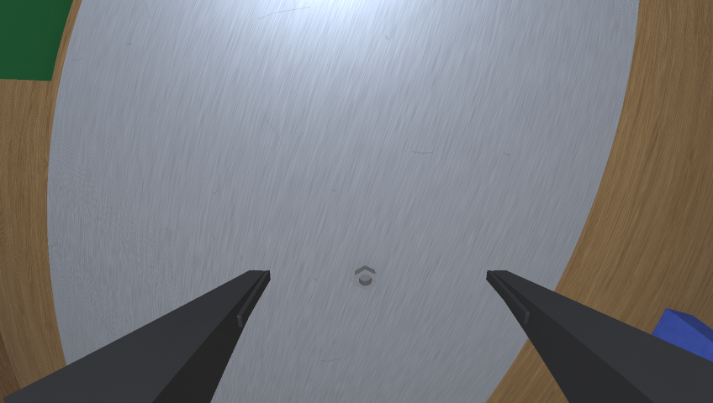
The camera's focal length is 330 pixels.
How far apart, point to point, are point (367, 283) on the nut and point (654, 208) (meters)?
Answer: 1.543 metres
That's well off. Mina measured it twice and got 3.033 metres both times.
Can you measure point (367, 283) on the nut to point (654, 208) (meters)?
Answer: 3.033 metres
